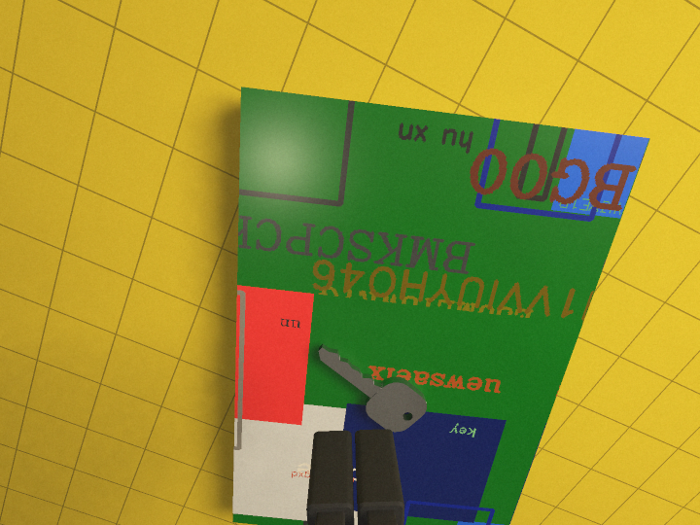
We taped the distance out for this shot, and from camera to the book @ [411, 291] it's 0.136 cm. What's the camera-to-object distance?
It looks closer to 0.136 m, so I'd double-check that 0.136 cm.
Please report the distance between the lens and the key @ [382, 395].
0.147 m
